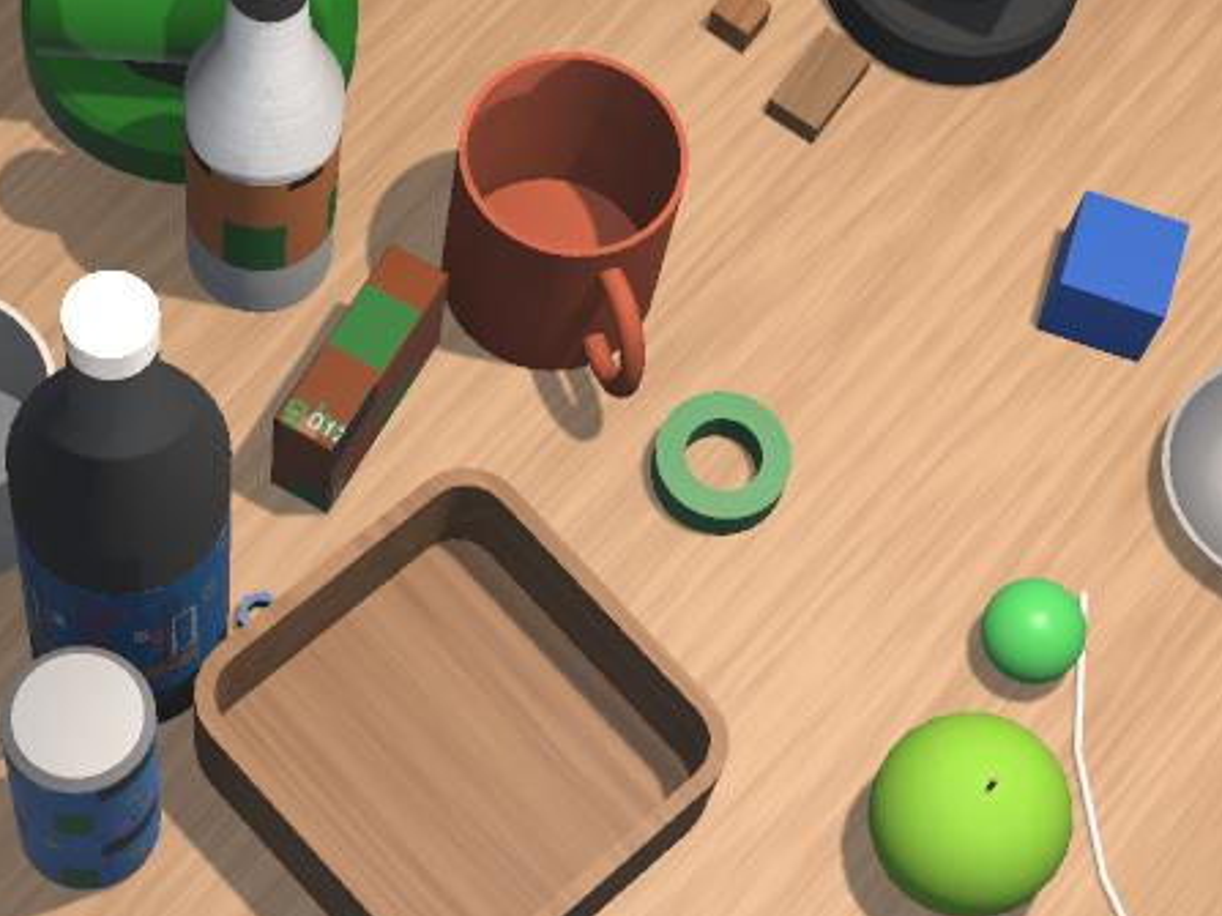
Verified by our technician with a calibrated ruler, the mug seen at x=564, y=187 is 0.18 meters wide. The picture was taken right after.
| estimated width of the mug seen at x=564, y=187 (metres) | 0.18 |
